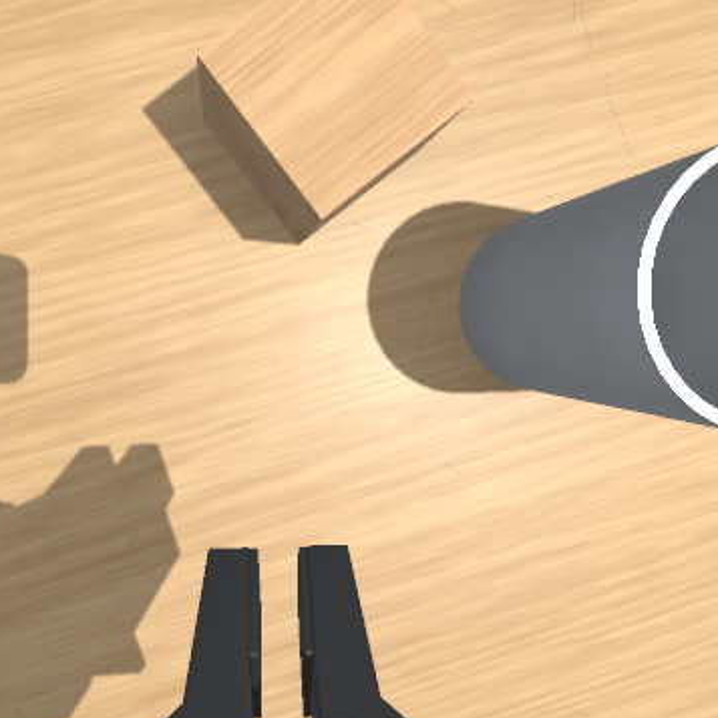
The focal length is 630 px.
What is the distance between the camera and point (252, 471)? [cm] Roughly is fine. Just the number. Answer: 24
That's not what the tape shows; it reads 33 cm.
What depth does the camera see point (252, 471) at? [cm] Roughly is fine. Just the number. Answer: 33
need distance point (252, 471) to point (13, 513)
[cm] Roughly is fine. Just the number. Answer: 12
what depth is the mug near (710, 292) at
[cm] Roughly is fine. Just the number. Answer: 30
